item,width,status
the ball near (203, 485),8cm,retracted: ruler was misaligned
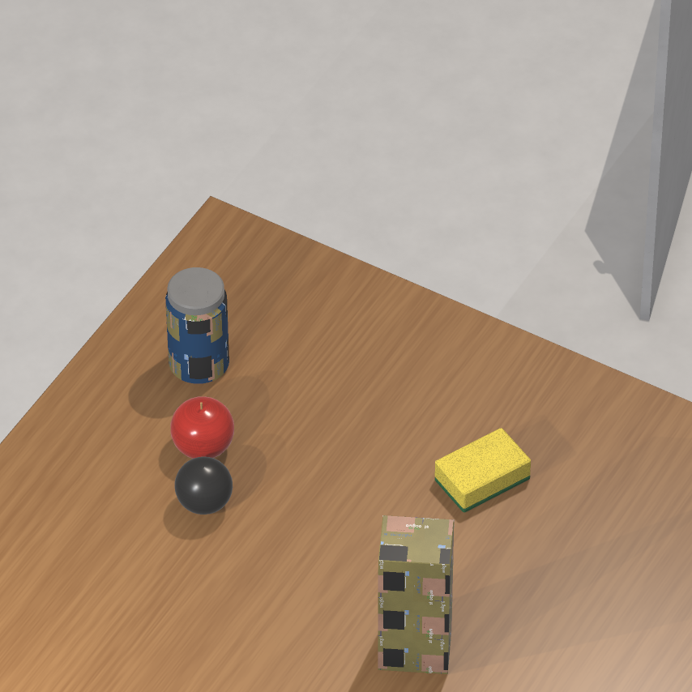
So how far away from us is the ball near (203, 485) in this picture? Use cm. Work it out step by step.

Physical span ≈ 6.5 cm
Edges: (175, 485), (232, 485)
Span in pixels = 232 - 175 = 57 px
Focal length ≈ 4440 px
Distance = focal length · physical span / span in pixels = 4440 · 6.5 / 57 = 506.3 cm
